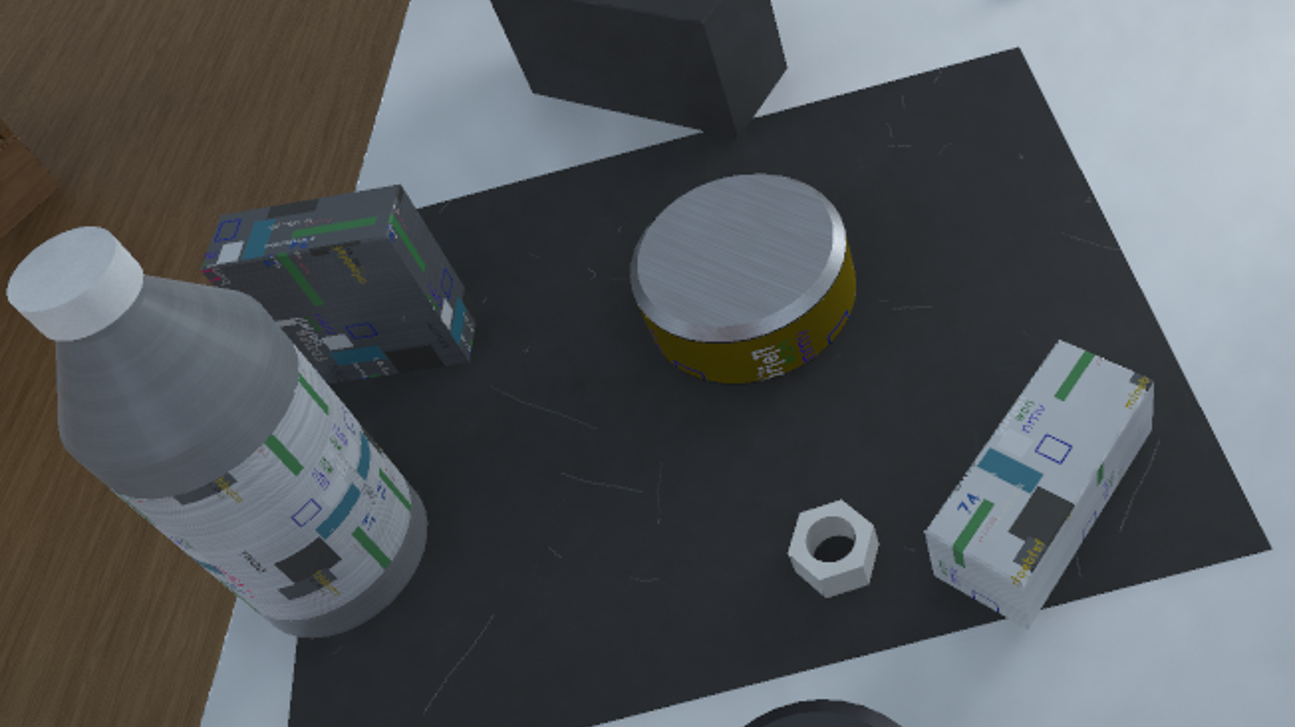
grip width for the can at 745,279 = 8 centimetres
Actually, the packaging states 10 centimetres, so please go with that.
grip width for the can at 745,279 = 10 centimetres
